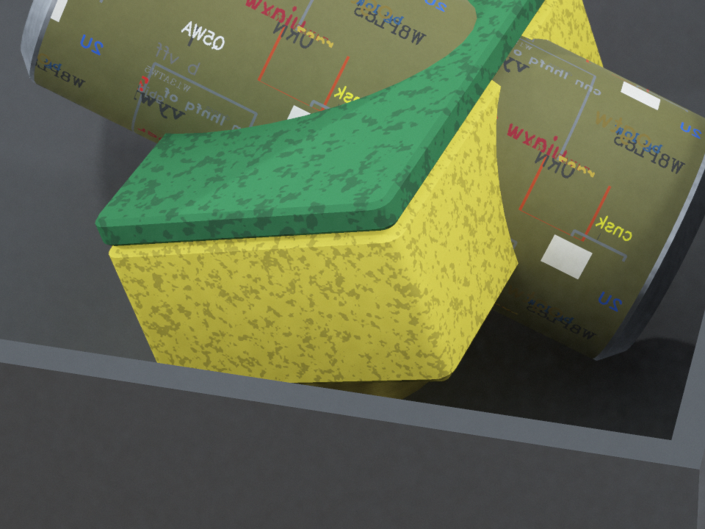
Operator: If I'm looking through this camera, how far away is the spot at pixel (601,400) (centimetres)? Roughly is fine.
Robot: roughly 52 centimetres
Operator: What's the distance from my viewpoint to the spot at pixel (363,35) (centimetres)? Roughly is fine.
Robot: roughly 48 centimetres
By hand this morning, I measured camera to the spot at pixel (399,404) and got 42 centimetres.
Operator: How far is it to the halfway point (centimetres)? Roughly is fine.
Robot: 21 centimetres
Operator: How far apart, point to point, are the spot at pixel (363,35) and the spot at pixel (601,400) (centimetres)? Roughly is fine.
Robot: roughly 9 centimetres
